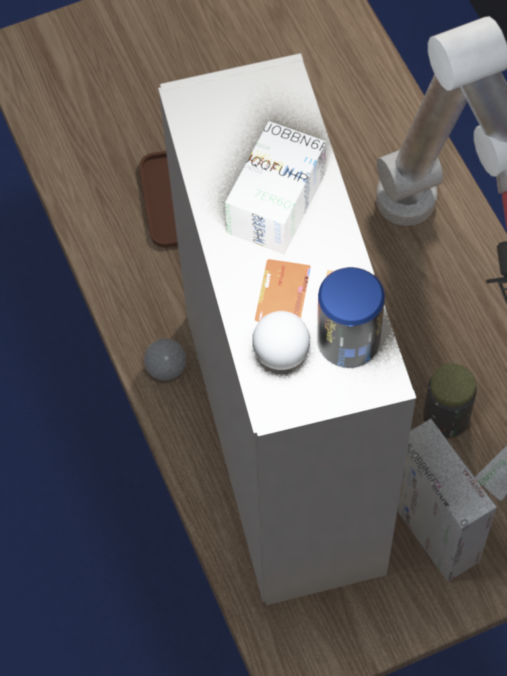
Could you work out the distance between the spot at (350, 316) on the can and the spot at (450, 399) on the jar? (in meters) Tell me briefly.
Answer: Around 0.65 m.
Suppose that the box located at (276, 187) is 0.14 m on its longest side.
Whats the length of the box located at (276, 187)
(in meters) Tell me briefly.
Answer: 0.14 m end to end.
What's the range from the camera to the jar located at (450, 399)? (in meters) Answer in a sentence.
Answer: The camera is 2.28 m from the jar located at (450, 399).
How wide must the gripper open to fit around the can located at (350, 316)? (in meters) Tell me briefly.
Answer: 0.07 m wide.
